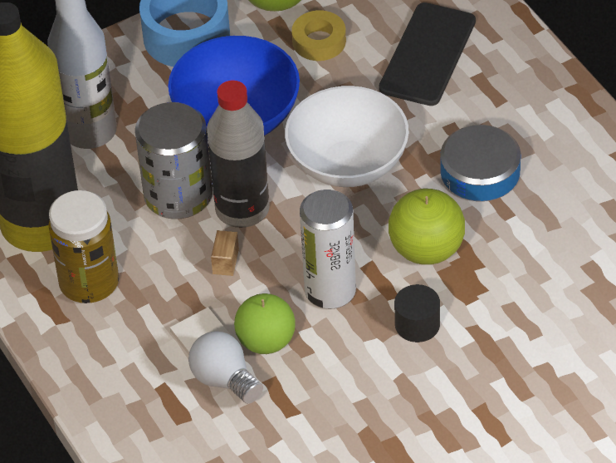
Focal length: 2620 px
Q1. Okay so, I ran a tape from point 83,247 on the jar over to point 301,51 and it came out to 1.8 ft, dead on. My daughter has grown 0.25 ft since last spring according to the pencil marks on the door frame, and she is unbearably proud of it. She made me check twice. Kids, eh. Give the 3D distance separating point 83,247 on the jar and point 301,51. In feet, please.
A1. 1.8

